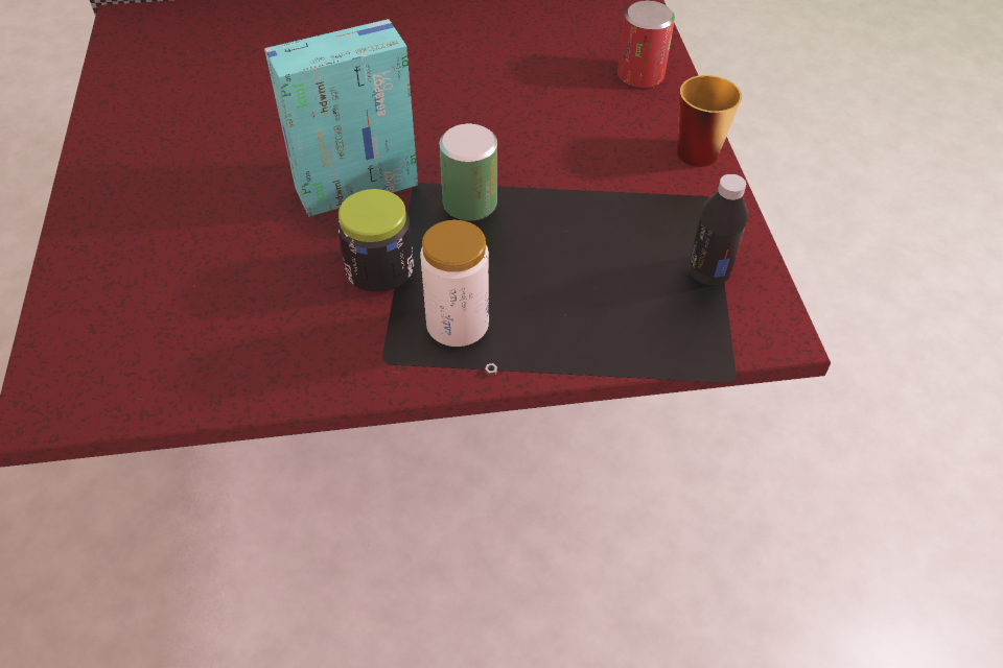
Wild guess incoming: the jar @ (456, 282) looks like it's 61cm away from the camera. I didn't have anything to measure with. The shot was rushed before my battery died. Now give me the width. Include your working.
Distance ≈ 101.9 cm
Edge pixels: (423, 283), (488, 283)
Apparent size = 488 − 423 = 65 px
Focal length ≈ 920 px
Physical size = distance × apparent size ÷ focal length = 101.9 × 65 ÷ 920 = 7.2 cm
